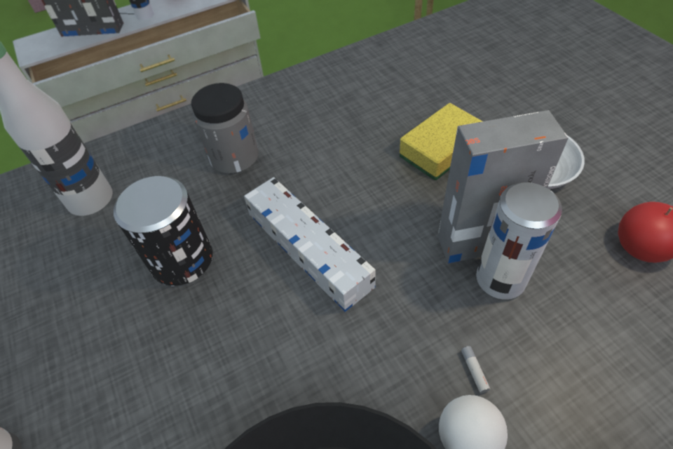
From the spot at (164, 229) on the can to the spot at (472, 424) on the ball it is 13 inches.
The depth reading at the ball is 15.8 inches.
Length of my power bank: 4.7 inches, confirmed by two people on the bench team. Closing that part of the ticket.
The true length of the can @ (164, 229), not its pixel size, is 4.9 inches.
